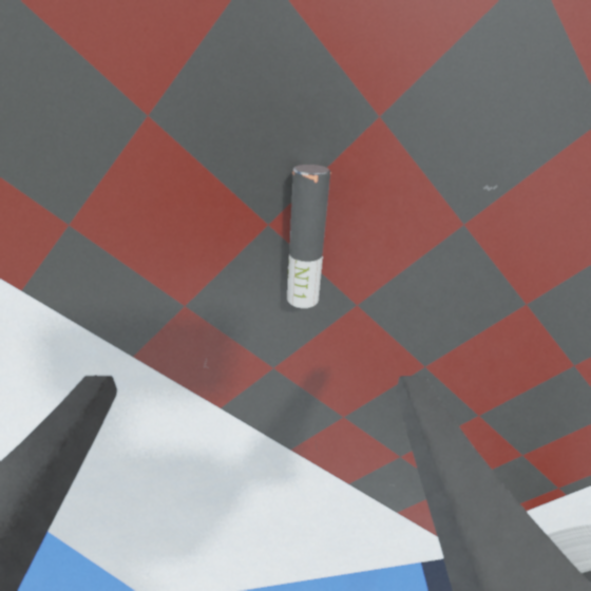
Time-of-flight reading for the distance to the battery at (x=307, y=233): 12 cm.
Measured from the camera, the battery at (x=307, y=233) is 12 cm away.
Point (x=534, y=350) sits 16.6 cm from the camera.
